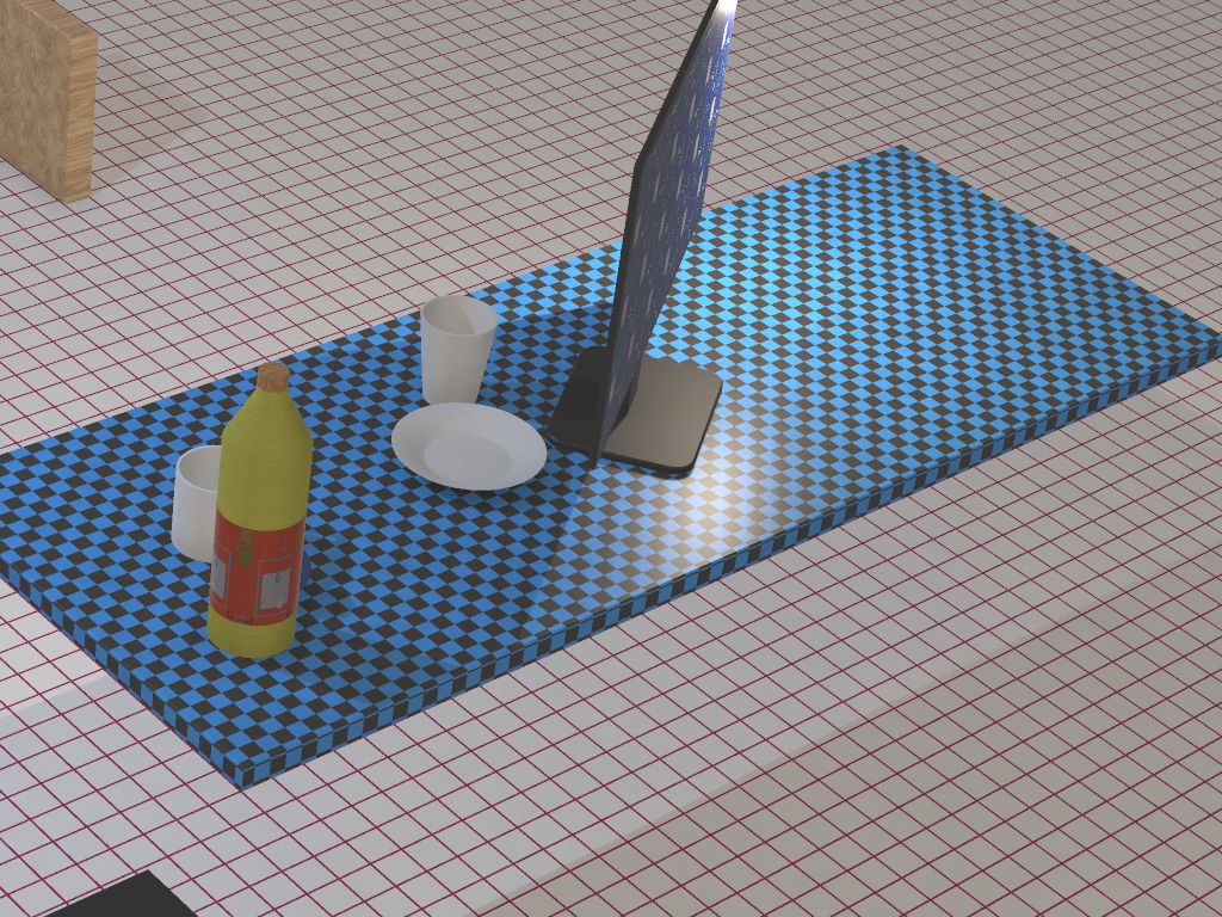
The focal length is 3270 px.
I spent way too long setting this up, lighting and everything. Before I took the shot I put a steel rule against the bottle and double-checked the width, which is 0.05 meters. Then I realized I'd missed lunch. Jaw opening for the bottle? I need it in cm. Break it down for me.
Real size = 5.0 cm (given)
There's nothing to calculate: the width is 5.0 cm.
